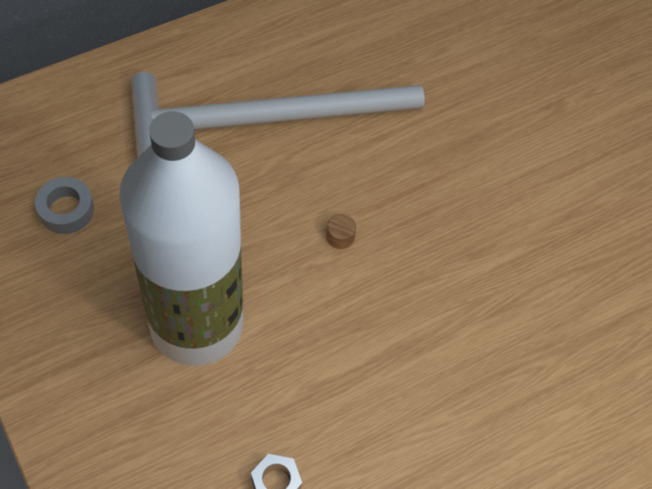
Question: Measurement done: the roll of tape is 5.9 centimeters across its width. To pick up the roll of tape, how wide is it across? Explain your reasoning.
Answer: Real span = 5.9 cm (your figure)
Answer: 5.9 cm
